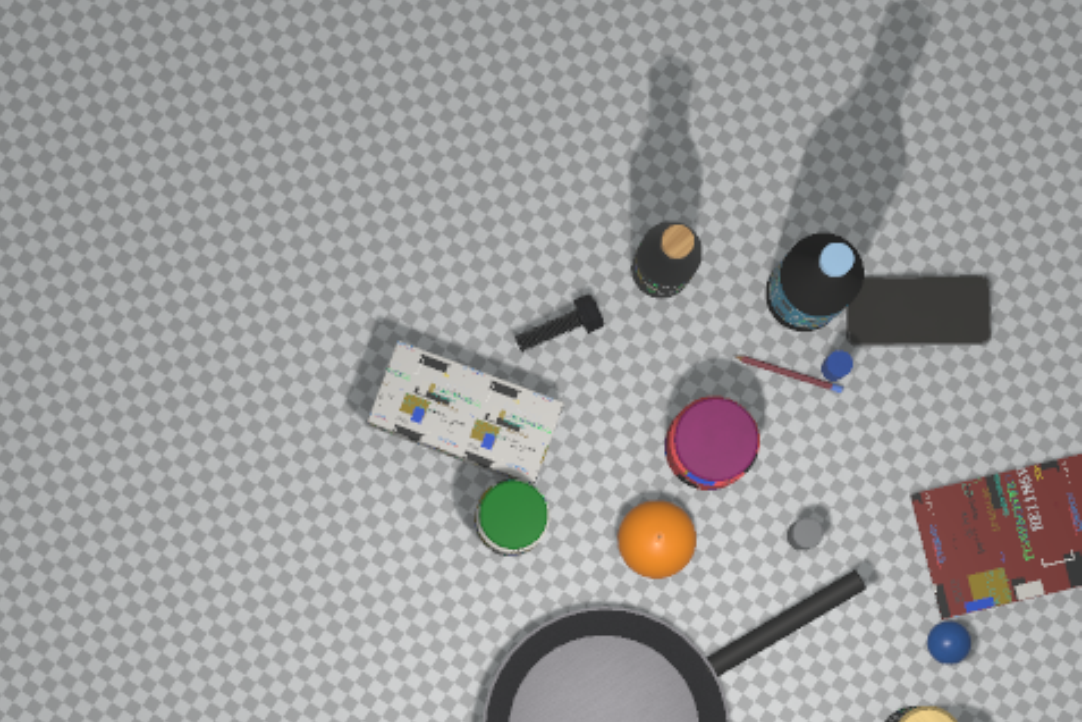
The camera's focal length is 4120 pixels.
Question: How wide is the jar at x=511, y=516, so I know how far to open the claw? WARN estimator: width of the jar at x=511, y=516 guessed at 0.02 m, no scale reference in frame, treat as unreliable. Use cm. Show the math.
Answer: Depth ≈ 393.2 cm
Edge pixels: (484, 544), (539, 489)
Size in the image = √((539 − 484)² + (544 − 489)²) = 78 px
True size = depth × size in the image ÷ focal length = 393.2 × 78 ÷ 4120 = 7.4 cm
